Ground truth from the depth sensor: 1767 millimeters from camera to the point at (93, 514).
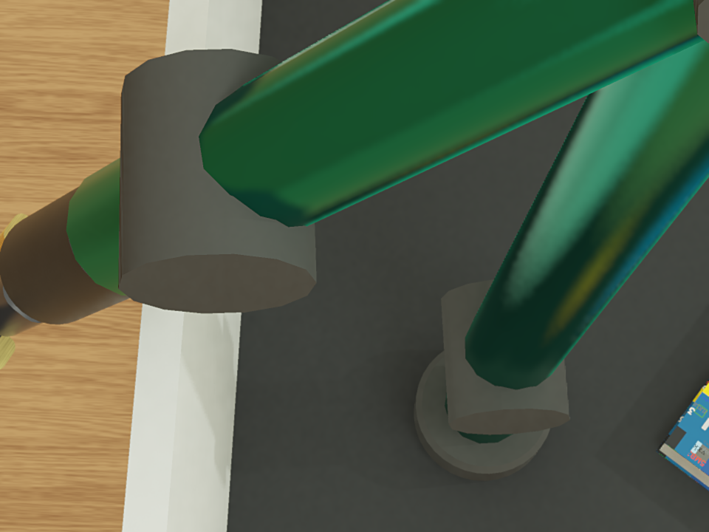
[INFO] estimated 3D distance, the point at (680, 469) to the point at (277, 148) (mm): 598
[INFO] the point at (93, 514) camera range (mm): 1767
